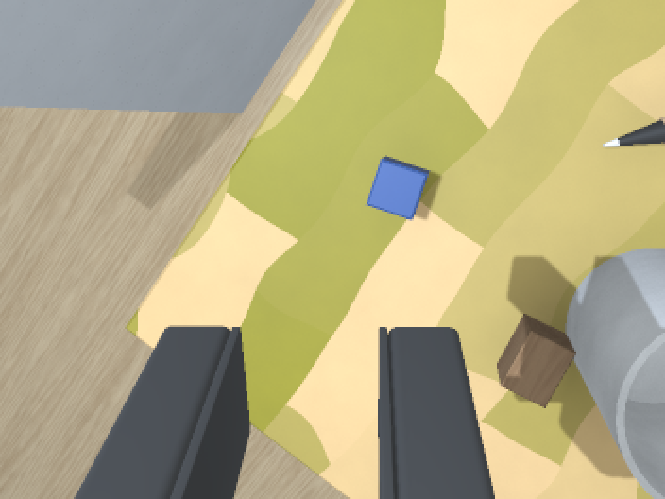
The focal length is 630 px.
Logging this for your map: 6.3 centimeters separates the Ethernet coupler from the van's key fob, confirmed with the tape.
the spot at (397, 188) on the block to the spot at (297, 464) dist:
115.9 centimeters.
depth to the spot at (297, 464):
137.2 centimeters.
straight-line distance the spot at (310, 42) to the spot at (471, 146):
92.4 centimeters.
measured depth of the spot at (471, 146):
33.7 centimeters.
